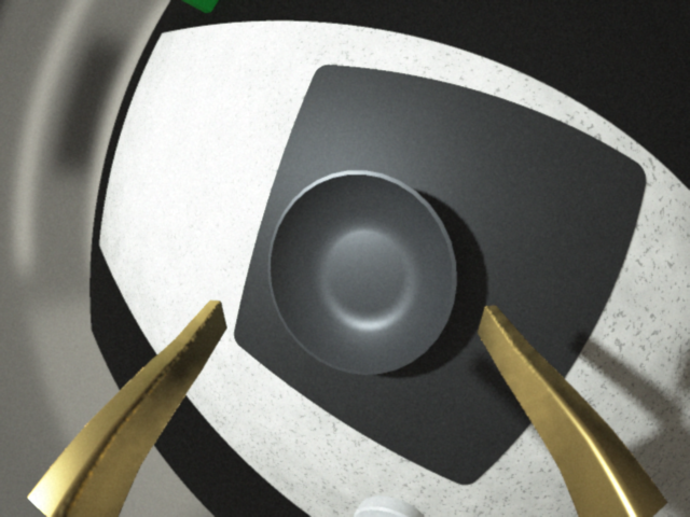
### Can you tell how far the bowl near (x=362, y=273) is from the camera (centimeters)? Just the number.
24.8

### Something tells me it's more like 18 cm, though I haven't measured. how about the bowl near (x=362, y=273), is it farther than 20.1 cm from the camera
Yes.

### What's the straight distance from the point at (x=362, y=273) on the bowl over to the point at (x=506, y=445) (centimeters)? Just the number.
21.9

